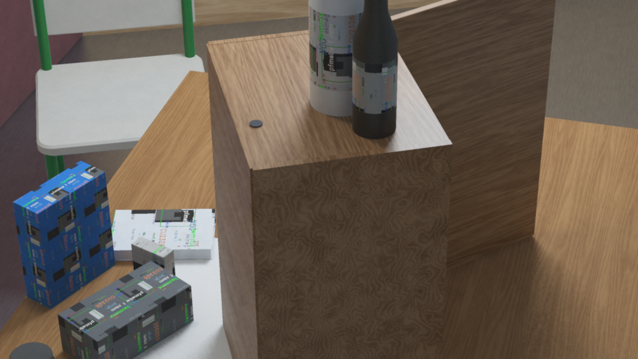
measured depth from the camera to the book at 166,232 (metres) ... 2.63
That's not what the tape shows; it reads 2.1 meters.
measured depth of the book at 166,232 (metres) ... 2.1
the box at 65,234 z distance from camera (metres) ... 1.95
